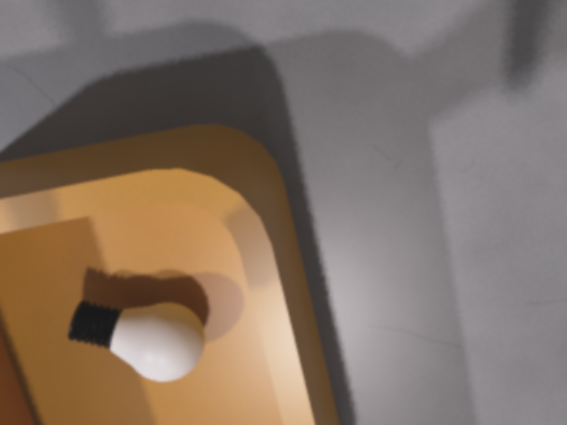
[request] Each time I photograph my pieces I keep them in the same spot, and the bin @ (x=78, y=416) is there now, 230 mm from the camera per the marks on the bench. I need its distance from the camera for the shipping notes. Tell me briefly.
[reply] It's 230 mm.
